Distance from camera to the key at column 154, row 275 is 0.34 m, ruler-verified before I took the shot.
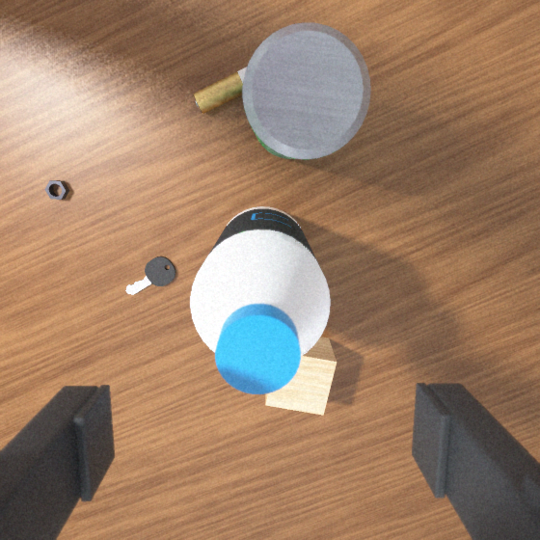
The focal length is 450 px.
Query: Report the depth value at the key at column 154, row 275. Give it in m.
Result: 0.34
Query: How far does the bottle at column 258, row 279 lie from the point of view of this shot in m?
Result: 0.184
